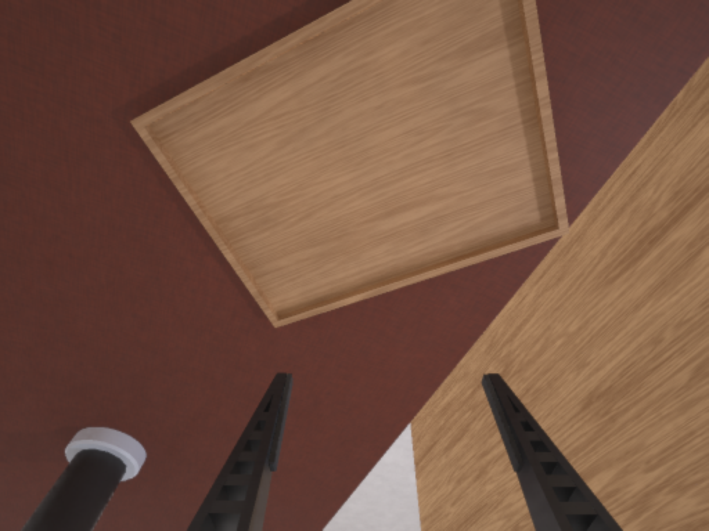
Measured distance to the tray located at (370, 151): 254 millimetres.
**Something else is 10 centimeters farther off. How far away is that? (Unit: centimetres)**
35.4 centimeters

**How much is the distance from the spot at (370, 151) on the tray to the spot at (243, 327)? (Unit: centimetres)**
Around 20.8 centimeters

